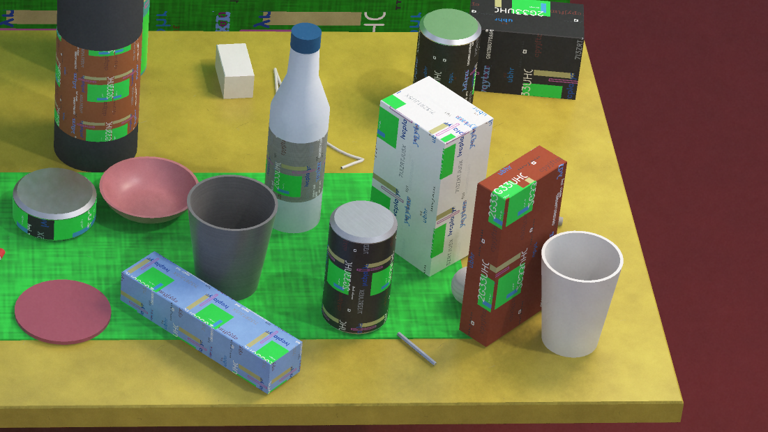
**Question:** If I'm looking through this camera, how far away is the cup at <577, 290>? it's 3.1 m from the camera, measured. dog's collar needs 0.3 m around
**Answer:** 3.1 m

